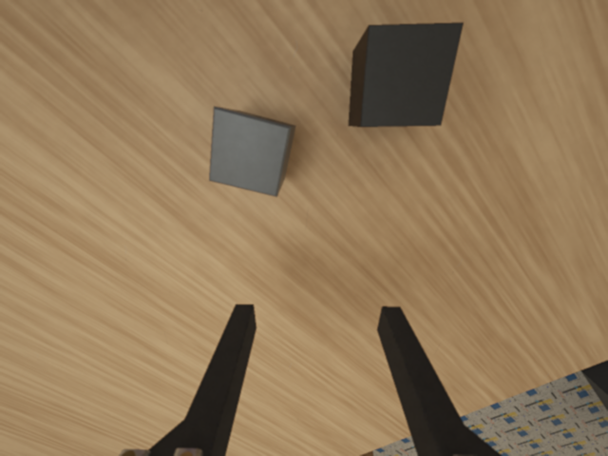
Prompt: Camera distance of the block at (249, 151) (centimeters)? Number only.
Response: 9.6

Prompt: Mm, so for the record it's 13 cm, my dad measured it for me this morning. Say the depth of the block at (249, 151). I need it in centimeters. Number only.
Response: 13

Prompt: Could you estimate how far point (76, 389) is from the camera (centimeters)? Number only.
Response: 32.2

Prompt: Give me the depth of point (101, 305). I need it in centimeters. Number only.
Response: 25.4

